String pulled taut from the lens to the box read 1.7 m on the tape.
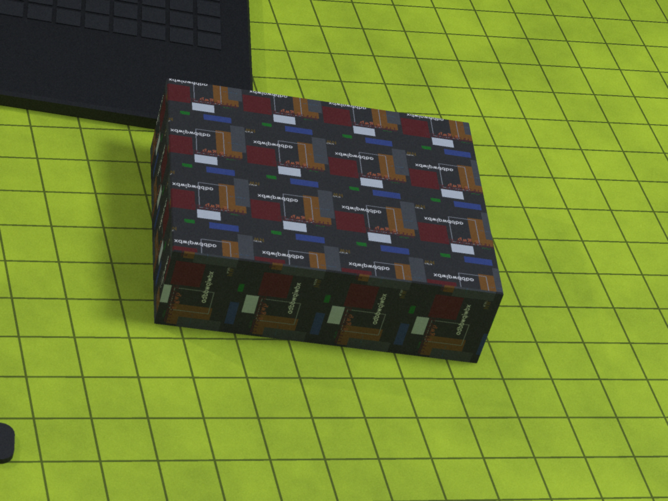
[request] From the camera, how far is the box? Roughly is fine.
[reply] You said it's 1.7 m.
